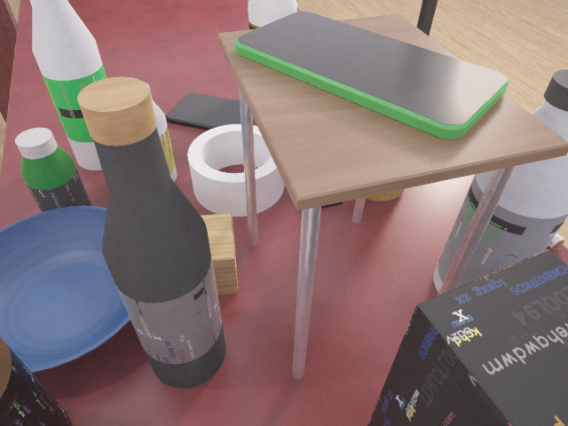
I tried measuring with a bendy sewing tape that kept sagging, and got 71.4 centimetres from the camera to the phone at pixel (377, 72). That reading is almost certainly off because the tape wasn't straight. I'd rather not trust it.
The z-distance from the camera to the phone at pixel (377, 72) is 24.3 centimetres.
